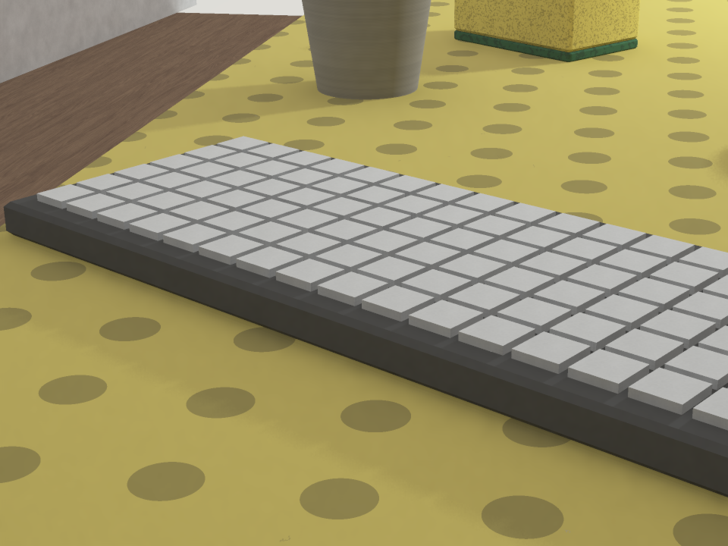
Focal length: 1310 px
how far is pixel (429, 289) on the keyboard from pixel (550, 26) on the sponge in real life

0.439 m.

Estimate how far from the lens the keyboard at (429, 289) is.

0.416 m.

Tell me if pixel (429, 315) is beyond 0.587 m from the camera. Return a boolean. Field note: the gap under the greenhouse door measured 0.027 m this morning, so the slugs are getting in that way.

False.

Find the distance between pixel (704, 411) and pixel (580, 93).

0.423 m.

